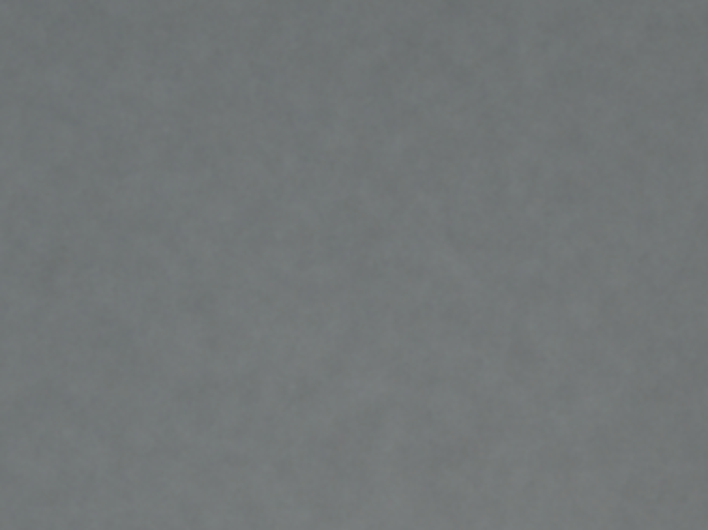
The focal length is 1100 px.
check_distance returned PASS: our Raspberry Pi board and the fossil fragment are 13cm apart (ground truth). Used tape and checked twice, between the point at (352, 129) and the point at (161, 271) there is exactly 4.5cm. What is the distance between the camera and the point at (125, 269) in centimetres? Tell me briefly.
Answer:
The depth is 20.9cm.
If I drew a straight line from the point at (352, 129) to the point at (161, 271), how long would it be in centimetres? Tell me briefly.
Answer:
It comes to 4.5cm.
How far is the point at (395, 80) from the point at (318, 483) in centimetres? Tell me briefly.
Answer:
It comes to 8cm.
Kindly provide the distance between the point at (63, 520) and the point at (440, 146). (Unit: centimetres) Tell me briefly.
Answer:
10.4cm
